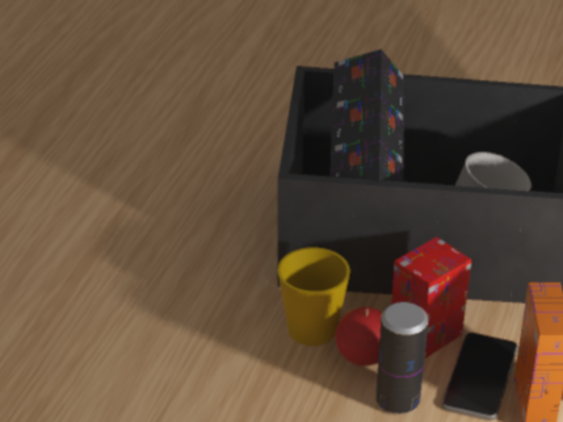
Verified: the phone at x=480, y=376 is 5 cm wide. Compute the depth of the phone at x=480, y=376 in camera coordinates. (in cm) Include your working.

Real span ≈ 5.0 cm (as stated)
Edge pixels: (455, 368), (507, 384)
Span in the image = √((507 - 455)² + (384 - 368)²) = 54 px
Focal length ≈ 1420 px
Distance from the camera = focal length · real span / span in the image = 1420 · 5.0 / 54 = 131.5 cm
